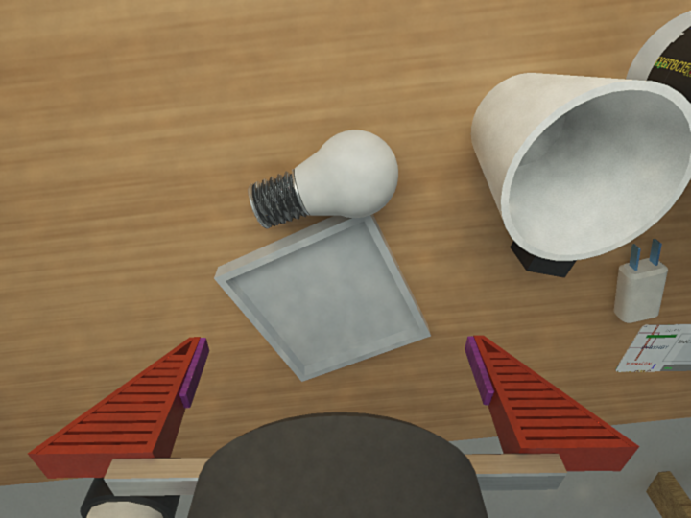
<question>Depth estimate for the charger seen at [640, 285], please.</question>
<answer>Depth: 26.6cm.</answer>
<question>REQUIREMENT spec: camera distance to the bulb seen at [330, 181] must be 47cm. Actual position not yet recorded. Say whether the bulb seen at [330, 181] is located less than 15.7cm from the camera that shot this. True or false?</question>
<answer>false</answer>
